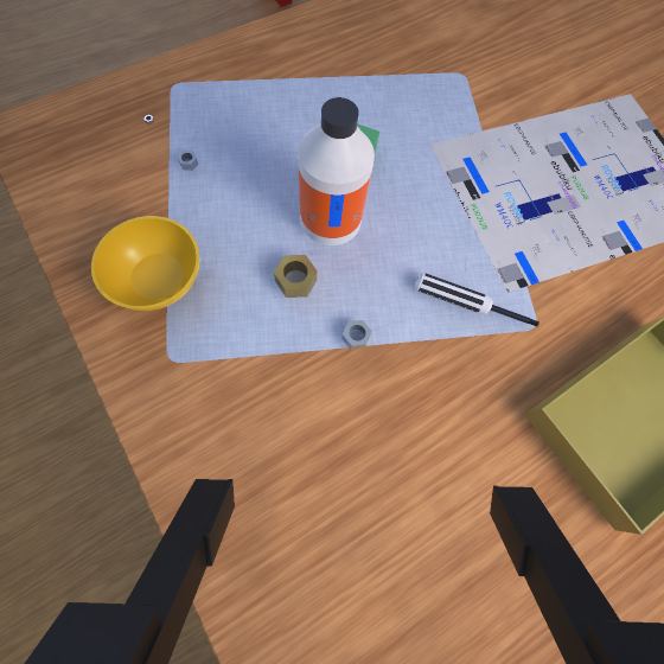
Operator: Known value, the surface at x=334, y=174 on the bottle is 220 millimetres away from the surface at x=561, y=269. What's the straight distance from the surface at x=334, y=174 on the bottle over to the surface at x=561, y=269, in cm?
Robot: 22cm
